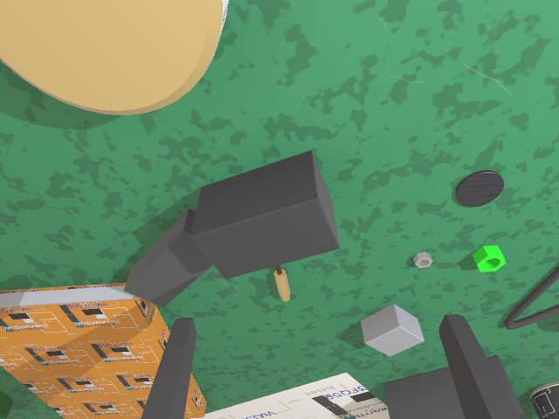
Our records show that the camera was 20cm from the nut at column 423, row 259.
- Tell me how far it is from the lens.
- 20cm.
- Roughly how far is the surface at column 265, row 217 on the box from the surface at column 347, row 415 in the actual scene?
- Approx. 28.4cm.
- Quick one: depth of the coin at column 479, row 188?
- Approx. 17.2cm.
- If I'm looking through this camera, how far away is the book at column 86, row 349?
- Approx. 24.1cm.
